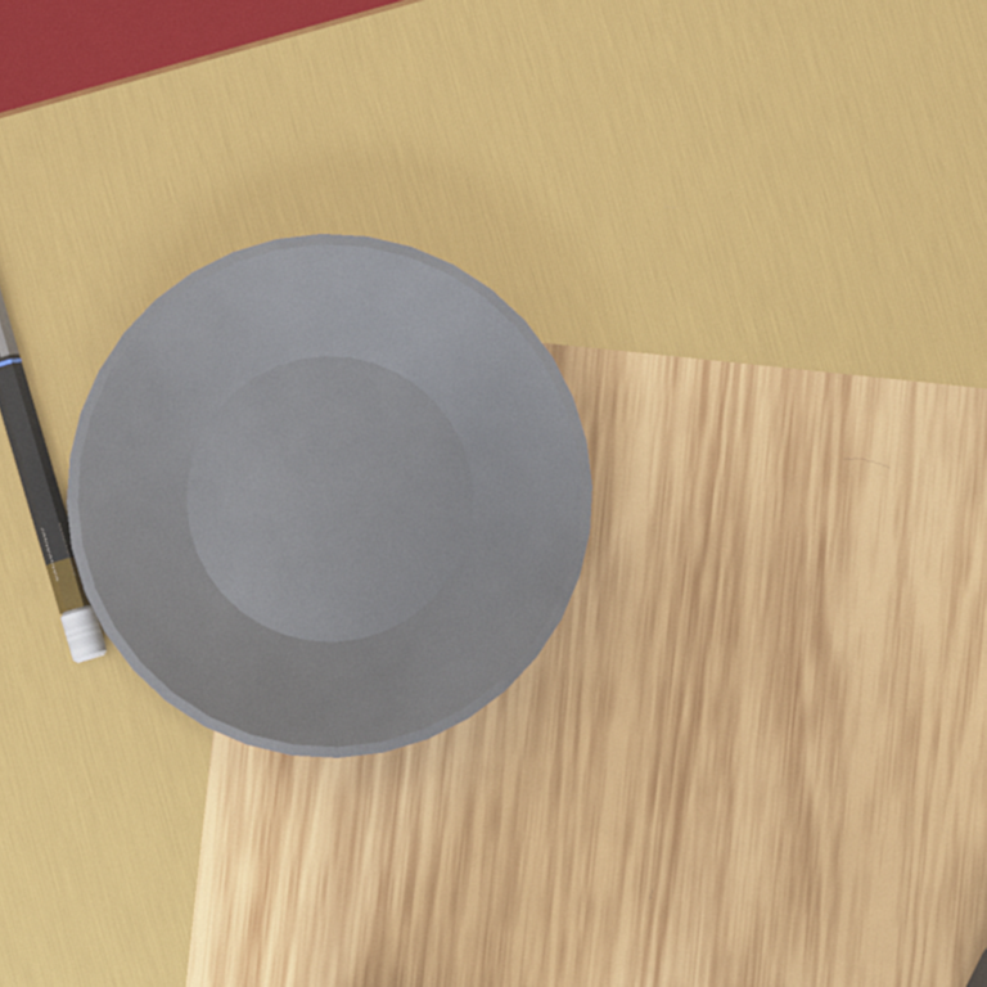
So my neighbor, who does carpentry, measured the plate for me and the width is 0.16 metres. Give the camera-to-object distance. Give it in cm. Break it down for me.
True size = 16.0 cm (as stated)
Endpoints: (95, 612), (563, 378)
Size in the image = √((563 - 95)² + (612 - 378)²) = 523 px
Focal length ≈ 2870 px
Depth = focal length × true size / size in the image = 2870 × 16.0 / 523 = 87.8 cm
